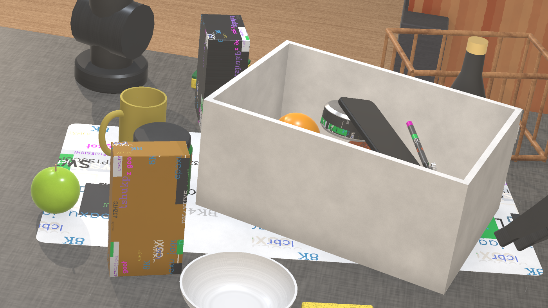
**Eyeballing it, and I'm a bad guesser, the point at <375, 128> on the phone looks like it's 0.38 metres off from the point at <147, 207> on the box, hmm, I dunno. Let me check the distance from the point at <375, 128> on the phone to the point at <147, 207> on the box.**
Approx. 0.36 metres.

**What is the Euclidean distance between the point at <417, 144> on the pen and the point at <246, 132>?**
Approx. 0.24 metres.

